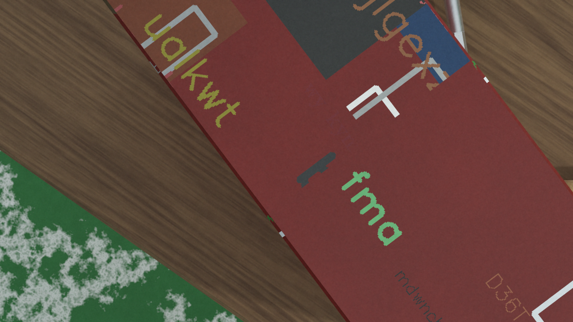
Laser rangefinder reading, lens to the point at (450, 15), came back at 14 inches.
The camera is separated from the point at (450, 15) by 14 inches.
